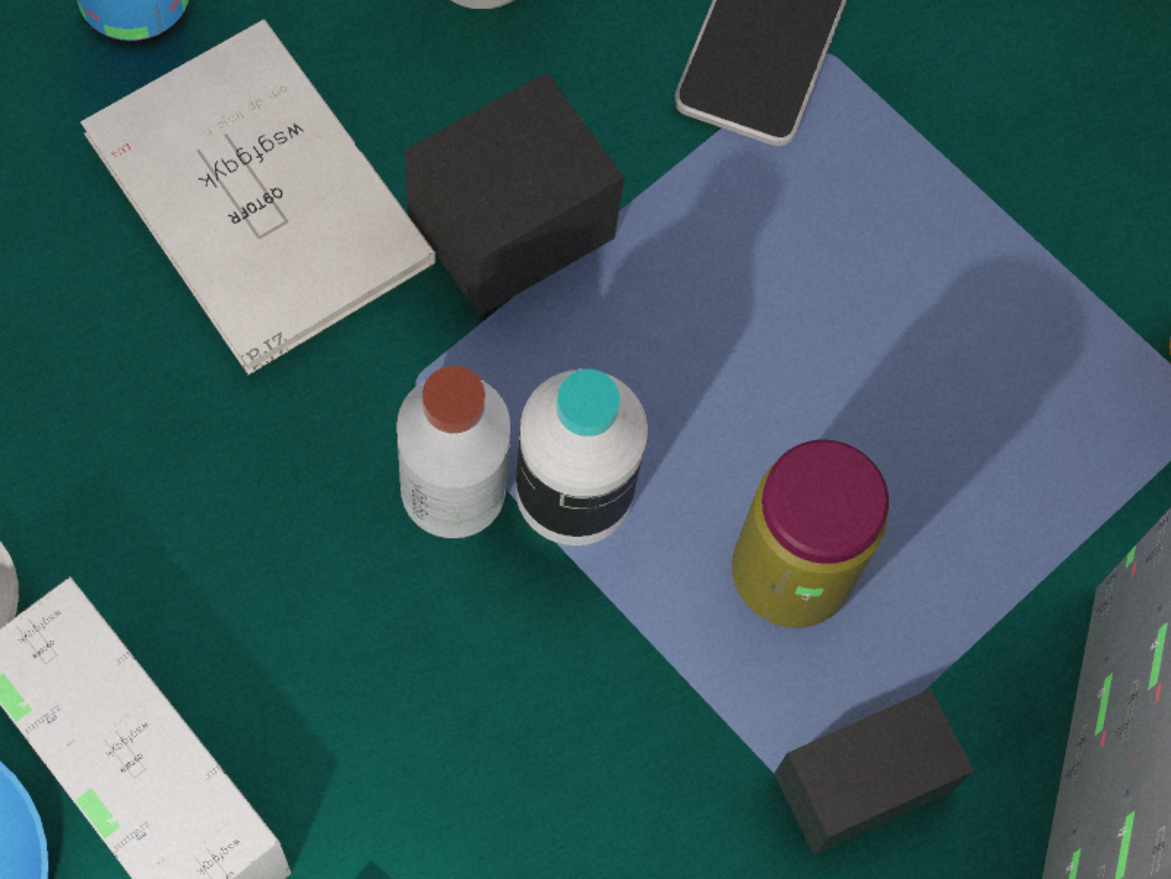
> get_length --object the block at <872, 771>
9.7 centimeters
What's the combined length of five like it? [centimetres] 48.5 centimeters
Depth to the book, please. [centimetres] Around 135.2 centimeters
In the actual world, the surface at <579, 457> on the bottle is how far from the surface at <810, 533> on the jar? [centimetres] Around 12.9 centimeters
